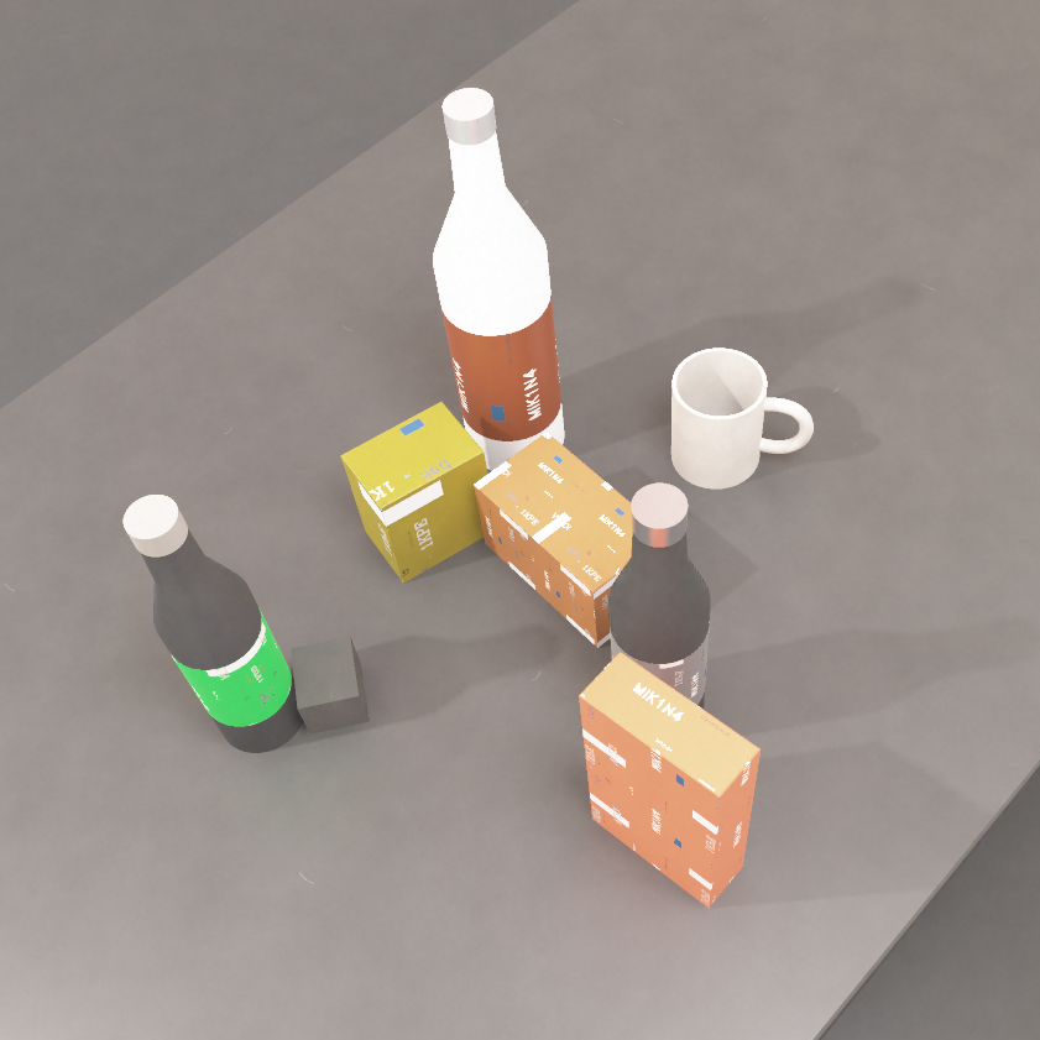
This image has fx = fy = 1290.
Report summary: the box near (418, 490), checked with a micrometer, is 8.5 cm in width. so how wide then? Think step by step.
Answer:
Physical span = 8.5 cm (your figure)
So the width is 8.5 cm.
